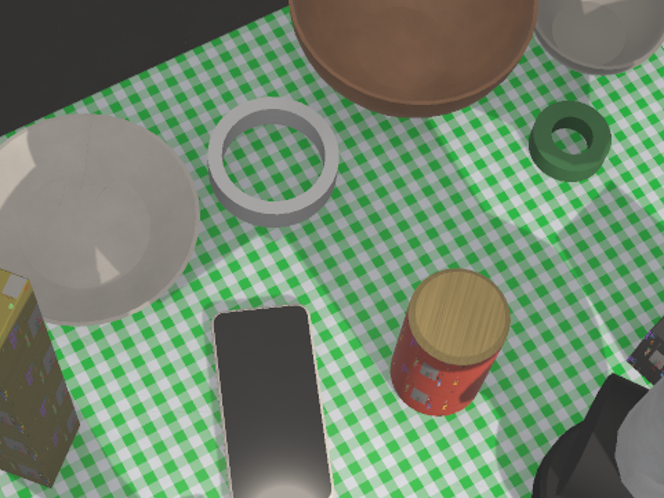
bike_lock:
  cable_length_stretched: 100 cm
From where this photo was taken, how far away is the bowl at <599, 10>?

About 114.9 cm

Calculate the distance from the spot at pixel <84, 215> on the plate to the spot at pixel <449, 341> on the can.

About 30.4 cm

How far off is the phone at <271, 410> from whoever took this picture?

About 99.7 cm

